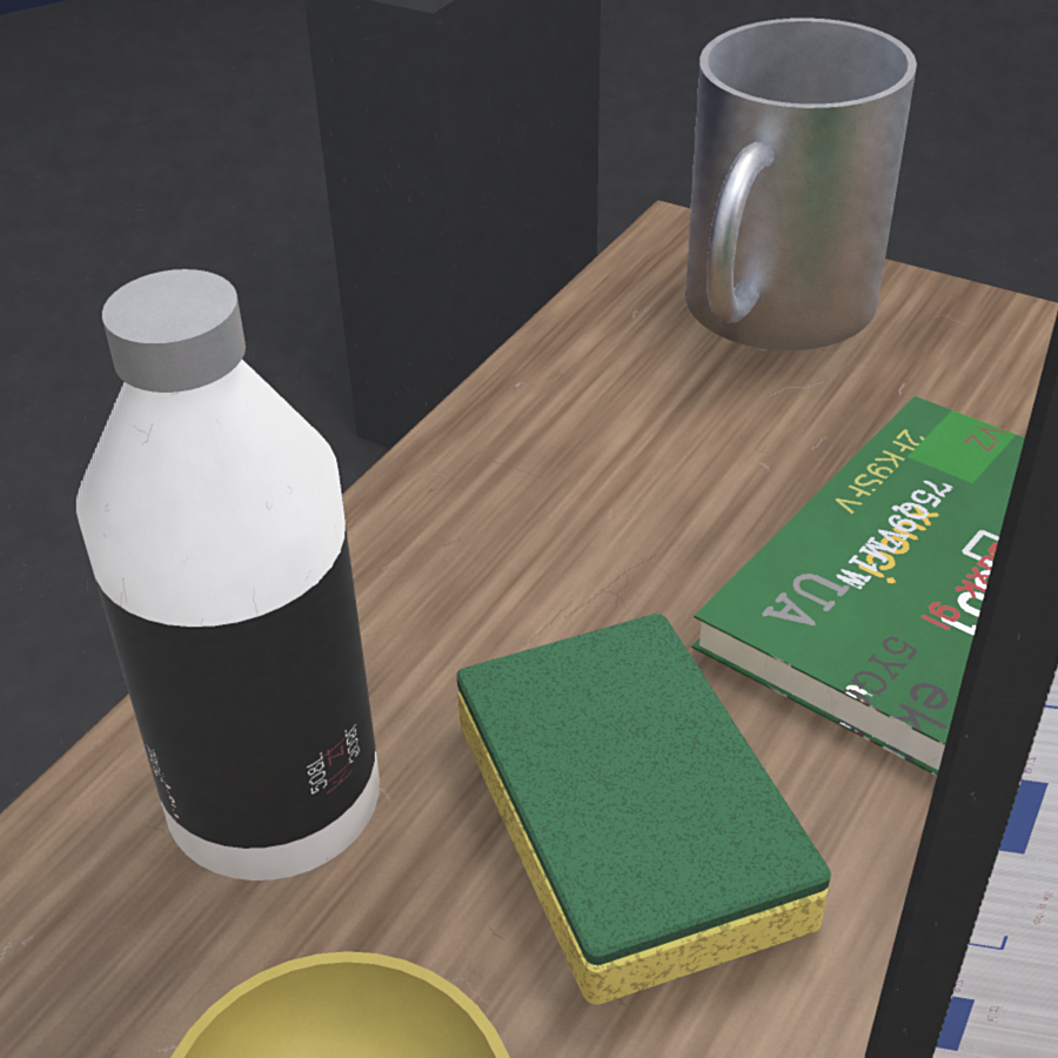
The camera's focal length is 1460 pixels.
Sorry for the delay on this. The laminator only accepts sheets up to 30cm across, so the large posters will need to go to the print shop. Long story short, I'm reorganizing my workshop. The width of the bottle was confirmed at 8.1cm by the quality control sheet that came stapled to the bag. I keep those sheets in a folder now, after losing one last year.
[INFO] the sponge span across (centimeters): 9.2
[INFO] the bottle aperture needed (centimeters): 8.1
